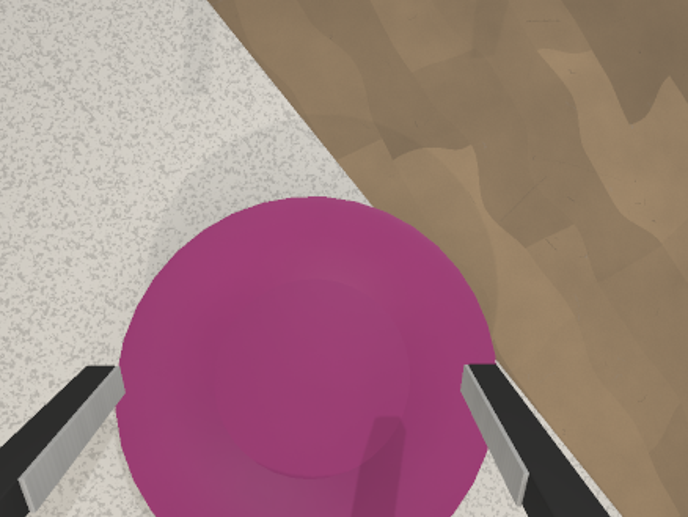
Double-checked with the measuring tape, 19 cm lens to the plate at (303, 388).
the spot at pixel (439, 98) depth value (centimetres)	23
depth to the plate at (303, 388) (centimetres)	19
